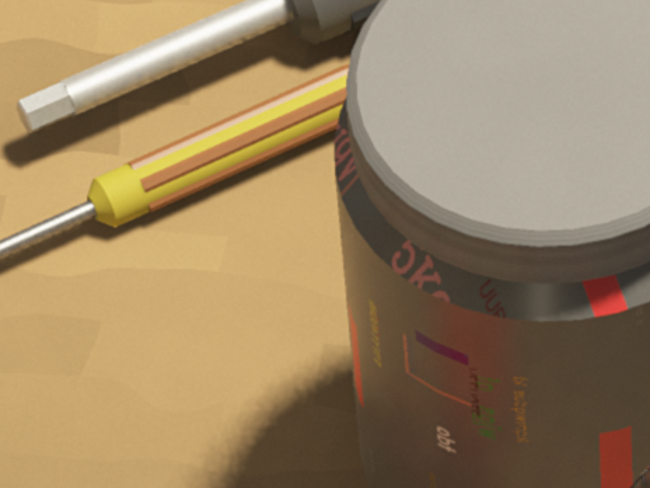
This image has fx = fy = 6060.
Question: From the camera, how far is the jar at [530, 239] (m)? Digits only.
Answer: 1.07

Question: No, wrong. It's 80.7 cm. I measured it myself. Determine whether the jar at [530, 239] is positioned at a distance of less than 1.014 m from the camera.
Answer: Yes

